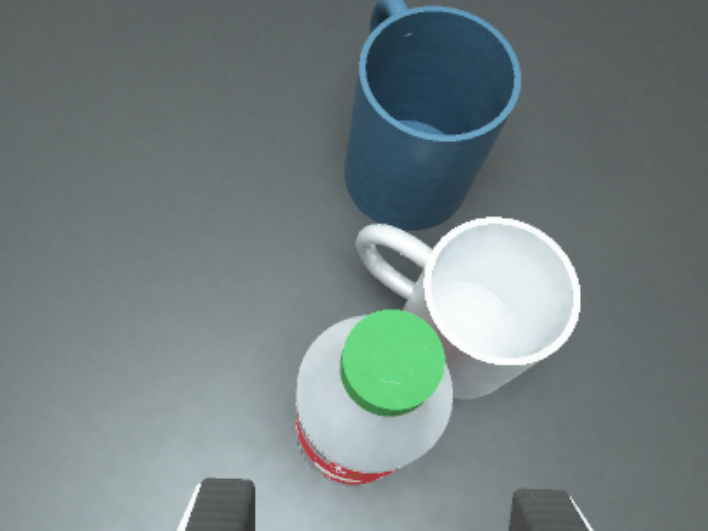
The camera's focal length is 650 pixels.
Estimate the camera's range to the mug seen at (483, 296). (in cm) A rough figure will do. The mug seen at (483, 296) sits about 36 cm away.
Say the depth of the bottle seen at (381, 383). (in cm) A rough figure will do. It's roughly 19 cm from the lens.
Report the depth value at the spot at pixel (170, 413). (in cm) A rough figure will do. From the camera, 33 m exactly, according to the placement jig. It looks closer to 33 cm, so I'd double-check that 33 m.
